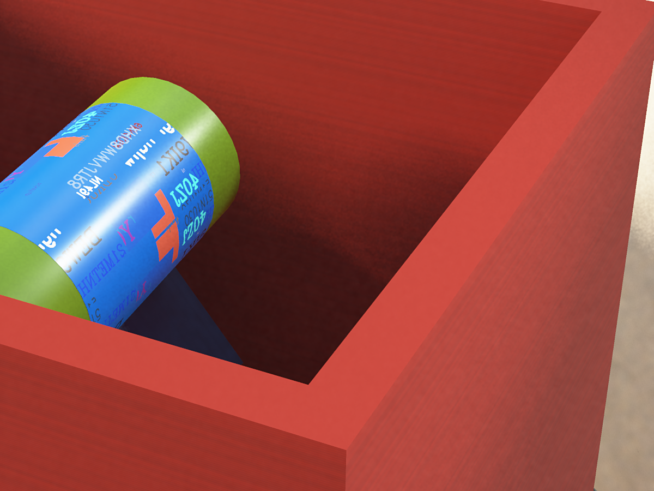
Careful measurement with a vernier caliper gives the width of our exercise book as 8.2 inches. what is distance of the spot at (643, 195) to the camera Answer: 37.2 inches
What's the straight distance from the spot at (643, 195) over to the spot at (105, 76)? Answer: 21.9 inches
